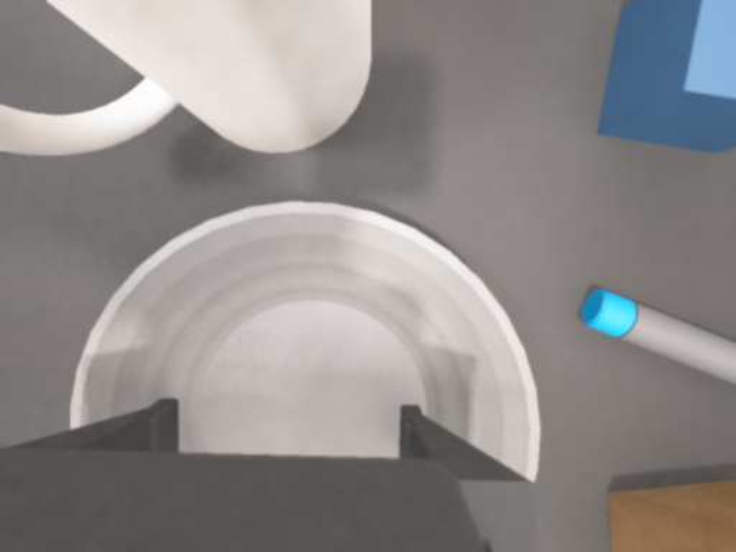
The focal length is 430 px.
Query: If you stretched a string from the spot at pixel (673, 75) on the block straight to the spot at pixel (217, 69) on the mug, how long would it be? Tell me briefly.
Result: I get 0.113 m.
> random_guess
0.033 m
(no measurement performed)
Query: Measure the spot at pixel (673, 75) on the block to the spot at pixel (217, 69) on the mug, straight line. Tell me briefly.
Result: 0.113 m
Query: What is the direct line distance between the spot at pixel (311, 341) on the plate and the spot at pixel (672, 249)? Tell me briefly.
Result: Around 0.13 m.
